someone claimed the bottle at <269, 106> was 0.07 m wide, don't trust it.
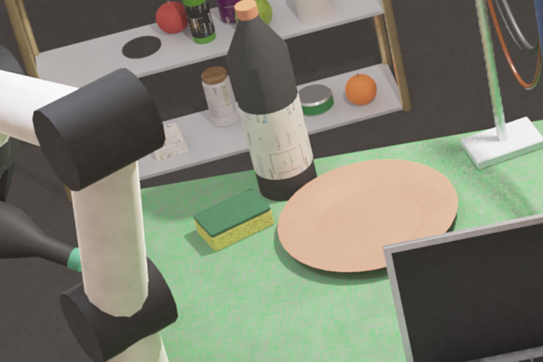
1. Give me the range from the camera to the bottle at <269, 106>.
2.69 m
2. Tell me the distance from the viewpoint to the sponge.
2.7 m
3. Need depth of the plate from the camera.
2.72 m
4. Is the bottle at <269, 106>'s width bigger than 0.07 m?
yes
